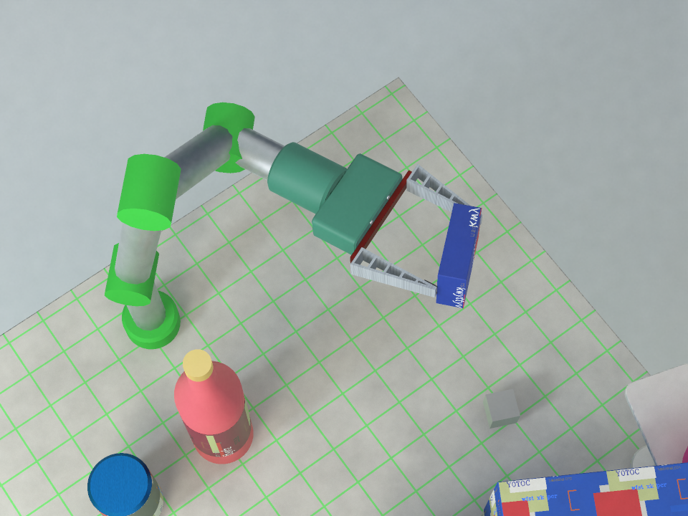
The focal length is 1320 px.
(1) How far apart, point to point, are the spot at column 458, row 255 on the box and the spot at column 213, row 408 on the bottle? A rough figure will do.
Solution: ~0.3 m
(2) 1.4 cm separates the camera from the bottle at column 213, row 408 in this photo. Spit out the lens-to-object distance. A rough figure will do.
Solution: About 1.4 m, going by the photo. Is 1.4 cm a typo?
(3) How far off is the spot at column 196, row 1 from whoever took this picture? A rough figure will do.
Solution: ~2.8 m
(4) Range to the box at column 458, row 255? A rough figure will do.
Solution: ~1.3 m
